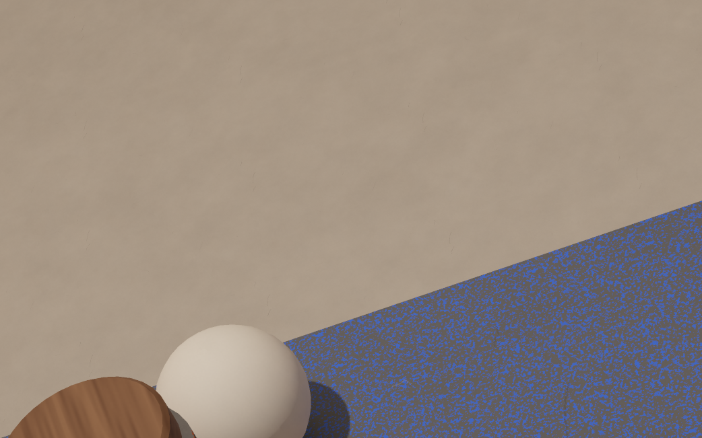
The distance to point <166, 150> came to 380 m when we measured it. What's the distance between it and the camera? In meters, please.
That 380 m doesn't fit this picture. I'd estimate 2.264 m.
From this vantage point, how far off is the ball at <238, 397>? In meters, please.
0.852 m
